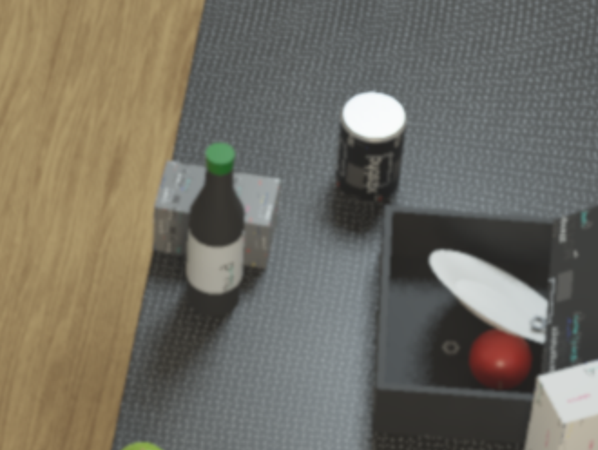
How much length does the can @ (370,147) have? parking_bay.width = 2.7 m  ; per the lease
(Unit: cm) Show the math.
Distance from the camera ≈ 354.5 cm
Edges: (365, 202), (375, 95)
Span in pixels = √((375 − 365)² + (202 − 95)²) = 107 px
Focal length ≈ 3140 px
Real span = distance from the camera × span in pixels ÷ focal length = 354.5 × 107 ÷ 3140 = 12.1 cm
